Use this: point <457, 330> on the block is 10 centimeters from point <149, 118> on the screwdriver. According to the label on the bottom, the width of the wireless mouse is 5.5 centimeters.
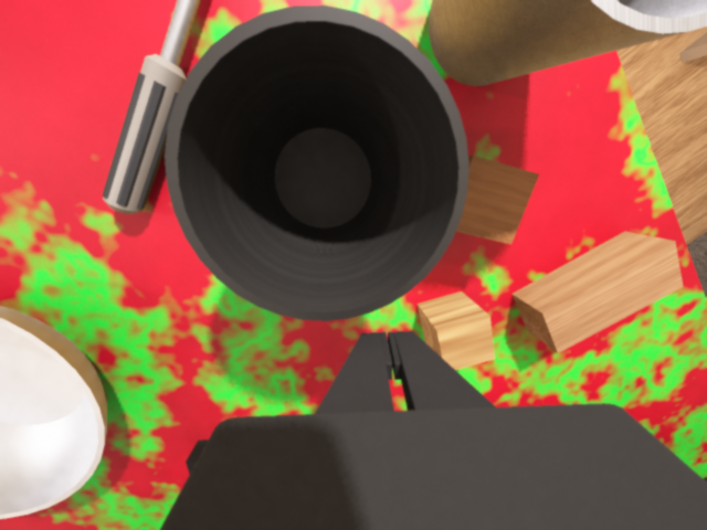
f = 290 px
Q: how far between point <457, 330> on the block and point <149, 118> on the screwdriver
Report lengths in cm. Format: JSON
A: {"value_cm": 10}
